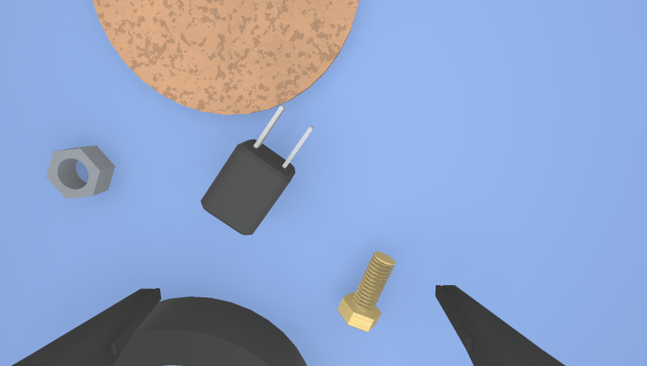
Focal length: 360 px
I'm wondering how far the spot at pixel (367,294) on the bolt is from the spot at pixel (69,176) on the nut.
131 millimetres
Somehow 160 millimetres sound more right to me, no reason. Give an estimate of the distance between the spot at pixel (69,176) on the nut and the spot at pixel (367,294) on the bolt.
Looks like 131 millimetres.
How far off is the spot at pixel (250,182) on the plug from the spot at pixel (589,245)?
Estimated: 143 millimetres.
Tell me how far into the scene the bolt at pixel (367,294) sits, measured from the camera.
Estimated at 146 millimetres.
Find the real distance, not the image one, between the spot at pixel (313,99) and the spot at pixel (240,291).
Just about 91 millimetres.
